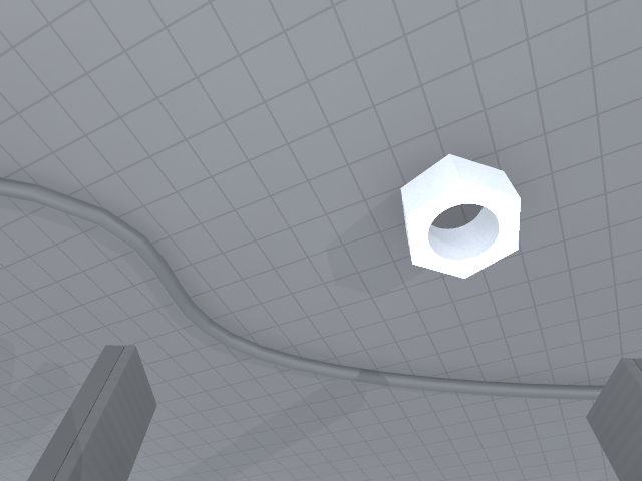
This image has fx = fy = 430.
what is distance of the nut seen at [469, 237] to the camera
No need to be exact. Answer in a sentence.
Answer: The depth is 11 centimeters.
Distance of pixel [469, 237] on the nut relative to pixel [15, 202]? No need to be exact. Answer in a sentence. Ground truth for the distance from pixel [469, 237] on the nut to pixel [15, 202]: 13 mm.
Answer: About 13 centimeters, going by the photo. Is 13 mm a typo?
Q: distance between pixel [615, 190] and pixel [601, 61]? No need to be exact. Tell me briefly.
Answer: Just about 3 centimeters.
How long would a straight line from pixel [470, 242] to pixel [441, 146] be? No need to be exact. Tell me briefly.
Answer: Around 3 centimeters.
